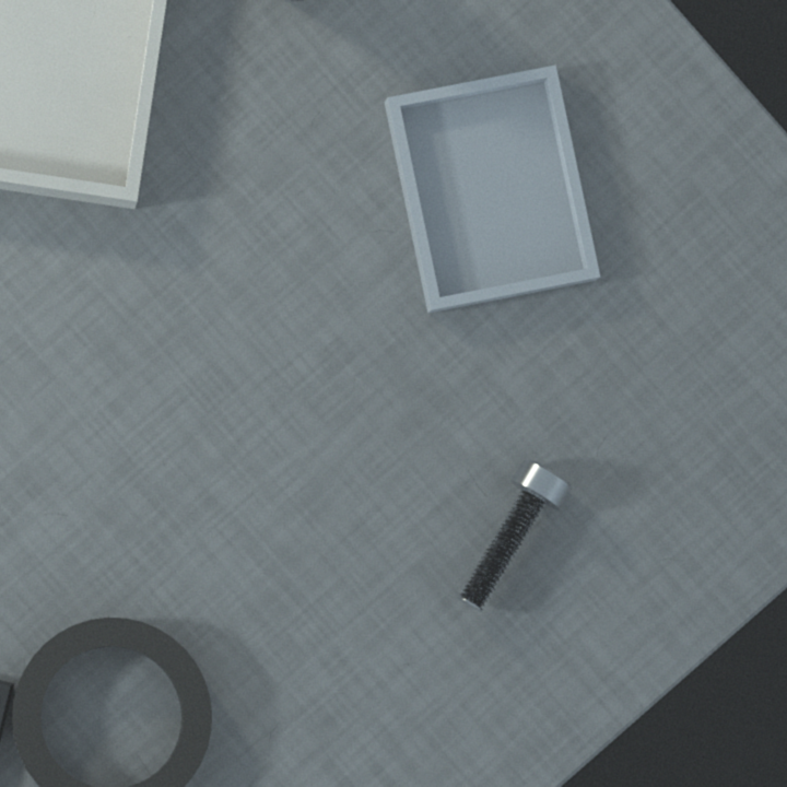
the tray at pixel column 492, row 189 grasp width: 0.1 metres
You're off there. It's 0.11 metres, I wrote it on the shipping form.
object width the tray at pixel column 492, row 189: 0.11 metres
